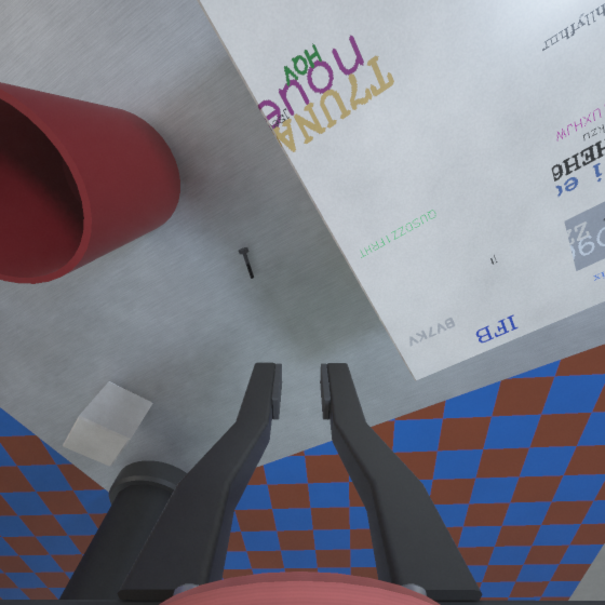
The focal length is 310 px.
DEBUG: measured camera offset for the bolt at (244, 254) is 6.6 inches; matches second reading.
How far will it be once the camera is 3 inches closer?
3.6 inches.
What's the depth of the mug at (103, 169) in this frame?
3.9 inches.
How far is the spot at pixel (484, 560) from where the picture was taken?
12.1 inches.
